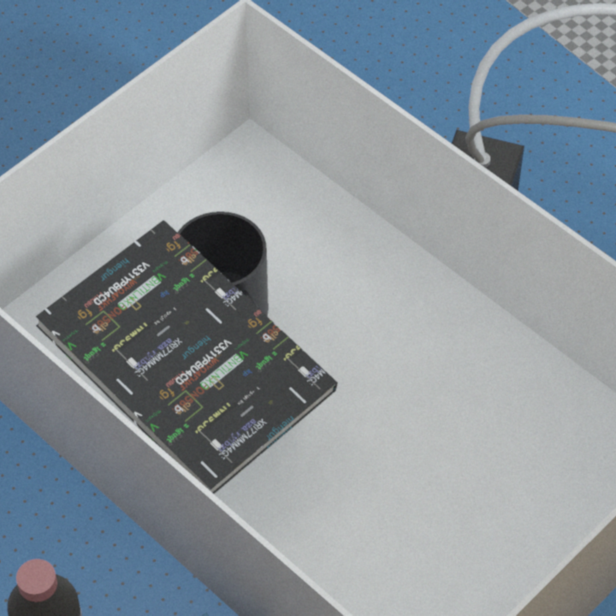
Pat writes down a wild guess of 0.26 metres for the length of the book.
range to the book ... 1.65 metres
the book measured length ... 0.22 metres
